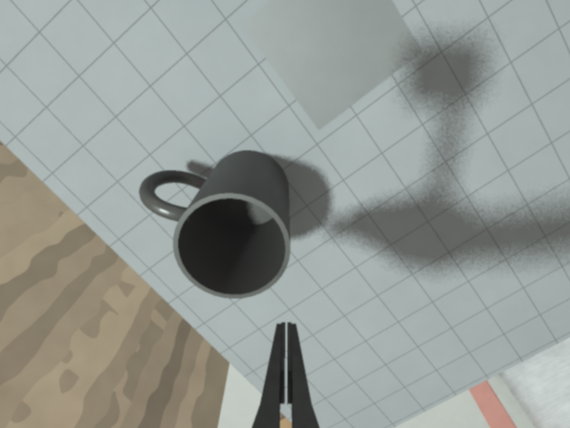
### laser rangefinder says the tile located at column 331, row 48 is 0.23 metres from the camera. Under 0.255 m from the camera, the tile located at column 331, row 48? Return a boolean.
True

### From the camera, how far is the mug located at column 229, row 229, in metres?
~0.258 m

